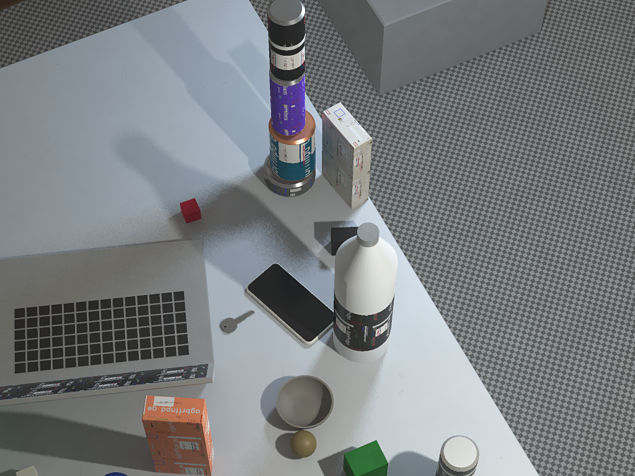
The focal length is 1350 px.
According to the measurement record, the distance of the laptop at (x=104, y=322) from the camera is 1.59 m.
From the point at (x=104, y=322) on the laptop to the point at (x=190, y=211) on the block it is 0.18 m.
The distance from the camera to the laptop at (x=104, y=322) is 1.59 m.
